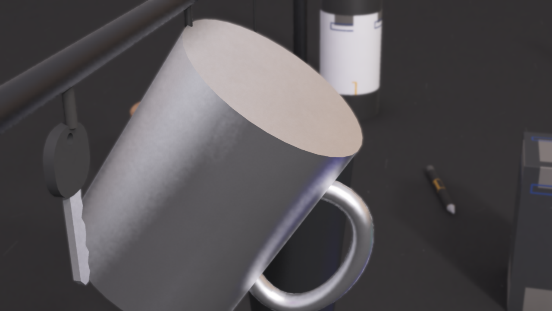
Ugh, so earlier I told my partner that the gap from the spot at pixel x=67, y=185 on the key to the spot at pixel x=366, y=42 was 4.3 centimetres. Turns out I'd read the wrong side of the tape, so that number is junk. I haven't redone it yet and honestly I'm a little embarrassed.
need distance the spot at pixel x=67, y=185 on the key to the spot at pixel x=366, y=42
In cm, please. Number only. 93.3
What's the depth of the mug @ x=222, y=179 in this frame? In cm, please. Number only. 31.3
